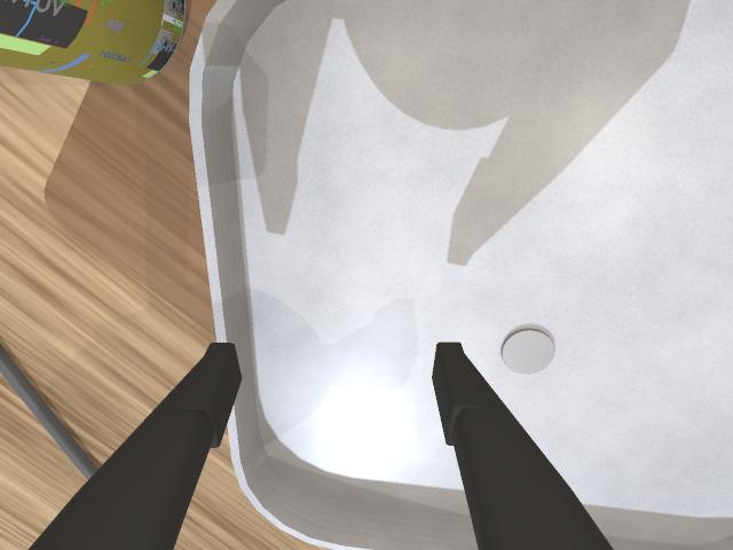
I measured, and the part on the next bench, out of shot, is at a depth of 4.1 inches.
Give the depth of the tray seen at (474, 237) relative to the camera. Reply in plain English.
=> Along the camera's viewing axis, the tray seen at (474, 237) is 5.5 inches out.
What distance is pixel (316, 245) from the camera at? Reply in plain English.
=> The range from the camera to pixel (316, 245) is 5.8 inches.
